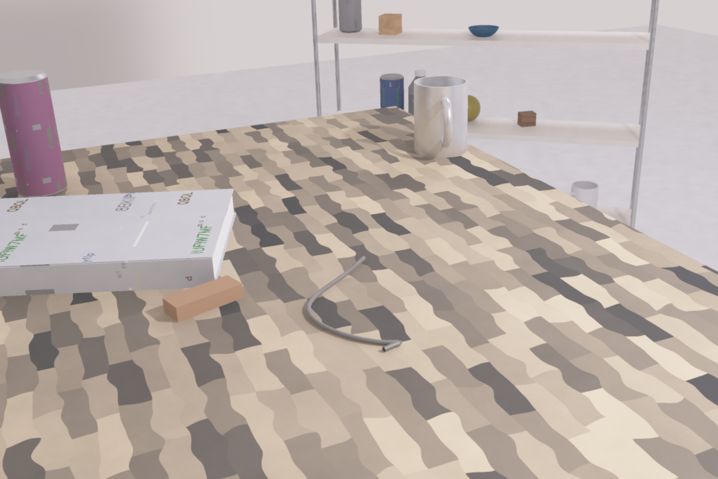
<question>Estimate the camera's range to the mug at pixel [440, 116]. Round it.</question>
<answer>97 centimeters</answer>
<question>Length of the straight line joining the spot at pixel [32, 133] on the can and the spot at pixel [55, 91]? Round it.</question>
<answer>450 centimeters</answer>
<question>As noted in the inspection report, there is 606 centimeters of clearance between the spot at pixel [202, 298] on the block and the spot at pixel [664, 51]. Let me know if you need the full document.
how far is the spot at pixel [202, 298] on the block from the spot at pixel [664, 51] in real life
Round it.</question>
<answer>606 centimeters</answer>
